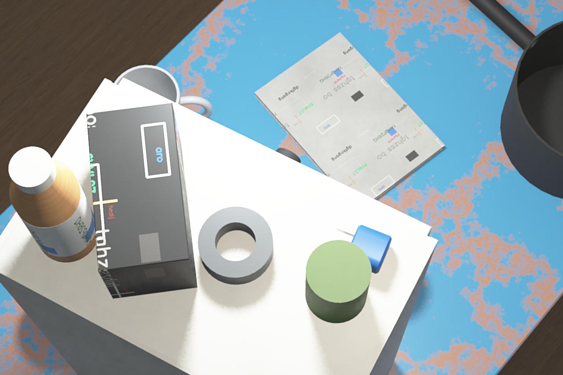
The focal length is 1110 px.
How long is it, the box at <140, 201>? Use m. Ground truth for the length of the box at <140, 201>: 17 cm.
0.17 m
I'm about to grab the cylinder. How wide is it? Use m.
0.056 m
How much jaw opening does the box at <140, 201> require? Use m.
0.083 m
